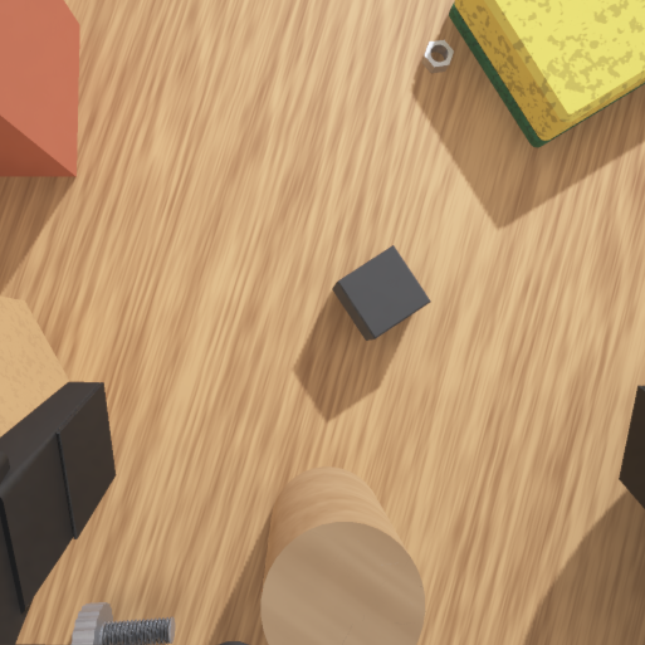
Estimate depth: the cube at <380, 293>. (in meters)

0.176 metres

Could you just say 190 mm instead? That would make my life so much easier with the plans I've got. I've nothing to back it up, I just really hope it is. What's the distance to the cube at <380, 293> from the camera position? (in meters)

0.176 metres

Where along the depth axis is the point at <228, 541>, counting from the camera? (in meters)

0.191 metres

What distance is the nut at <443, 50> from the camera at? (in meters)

0.202 metres

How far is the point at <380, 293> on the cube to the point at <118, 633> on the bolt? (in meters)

0.138 metres

